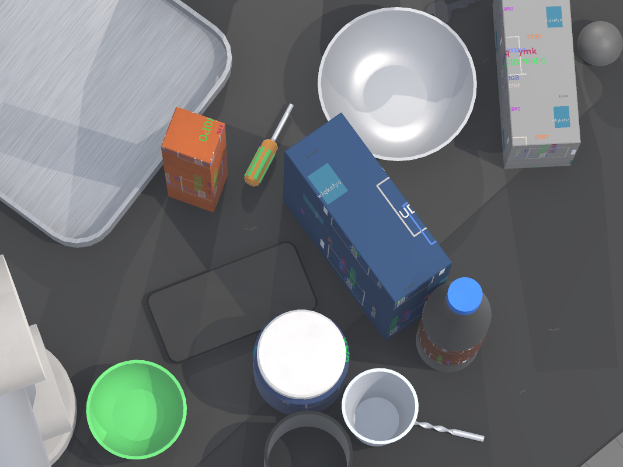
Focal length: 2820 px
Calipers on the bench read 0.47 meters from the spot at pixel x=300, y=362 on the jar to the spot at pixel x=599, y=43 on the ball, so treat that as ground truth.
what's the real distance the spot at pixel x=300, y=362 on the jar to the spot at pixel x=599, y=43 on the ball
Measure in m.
0.47 meters
